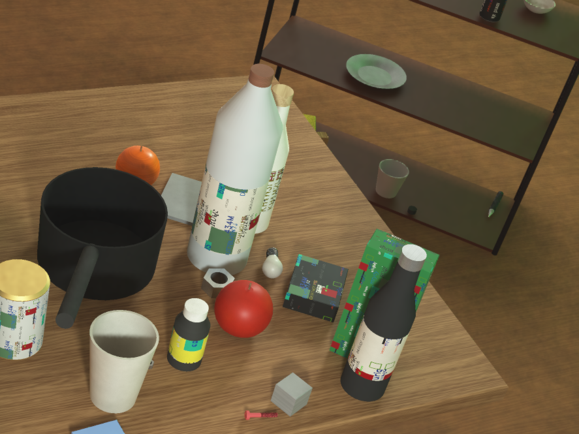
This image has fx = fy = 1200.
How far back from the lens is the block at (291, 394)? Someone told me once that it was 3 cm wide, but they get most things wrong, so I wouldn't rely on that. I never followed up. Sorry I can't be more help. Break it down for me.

Actual span ≈ 4.6 cm
Opposite edges: (277, 383), (305, 405)
Span in the image = √((305 − 277)² + (405 − 383)²) = 36 px
Distance = focal length × actual span ÷ span in the image = 1200 × 4.6 ÷ 36 = 153.3 cm
